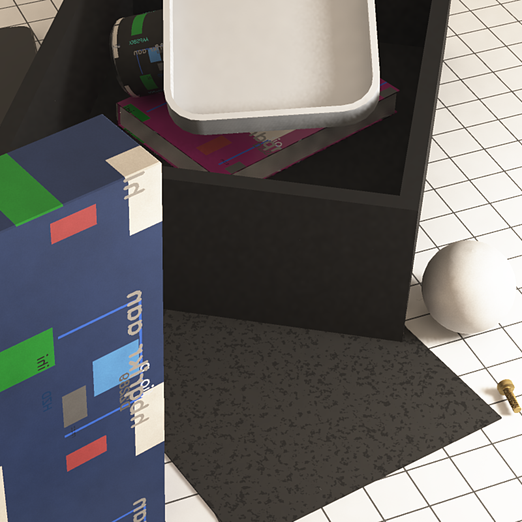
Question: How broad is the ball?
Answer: about 6.5 cm

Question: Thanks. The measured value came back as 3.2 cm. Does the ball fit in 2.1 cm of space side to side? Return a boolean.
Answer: false

